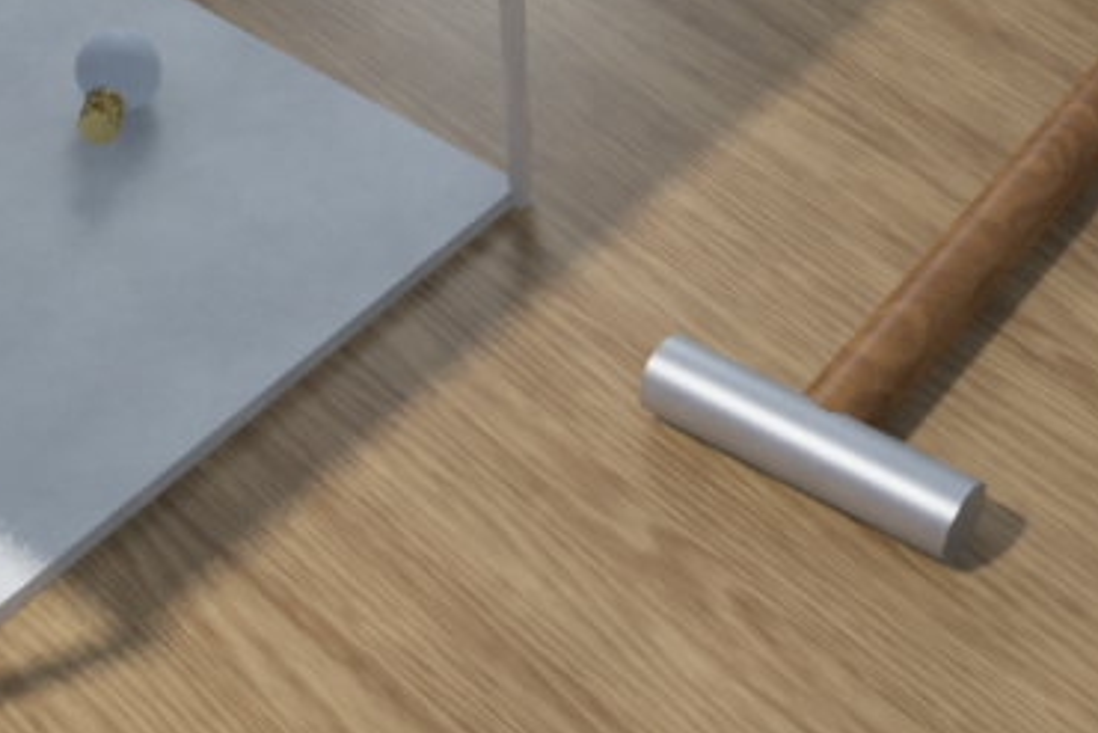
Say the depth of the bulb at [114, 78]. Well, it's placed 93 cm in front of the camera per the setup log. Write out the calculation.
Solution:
Distance from the camera = 93.0 cm (your figure)
There's nothing to calculate: the depth is 93.0 cm.
